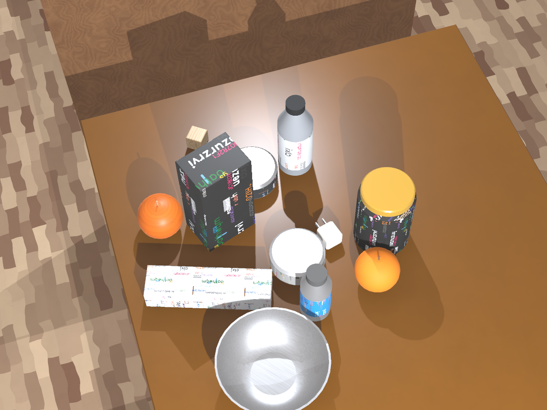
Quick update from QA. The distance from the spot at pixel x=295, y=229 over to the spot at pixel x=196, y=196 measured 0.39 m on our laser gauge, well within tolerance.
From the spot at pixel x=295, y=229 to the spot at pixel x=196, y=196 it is 0.39 m.
